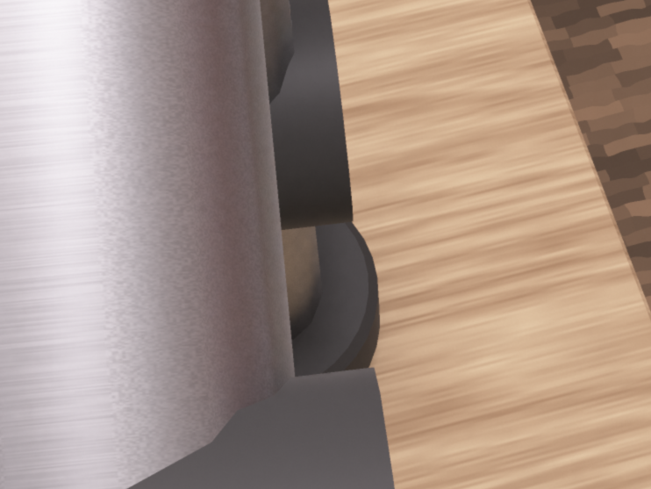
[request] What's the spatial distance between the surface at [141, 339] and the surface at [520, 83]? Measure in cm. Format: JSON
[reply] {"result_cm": 69.5}
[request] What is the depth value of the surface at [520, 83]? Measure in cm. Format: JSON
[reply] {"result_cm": 97.4}
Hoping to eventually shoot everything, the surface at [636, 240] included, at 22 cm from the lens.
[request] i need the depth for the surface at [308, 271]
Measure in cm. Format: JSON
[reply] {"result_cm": 84.2}
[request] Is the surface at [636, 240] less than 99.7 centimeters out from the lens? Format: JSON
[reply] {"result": false}
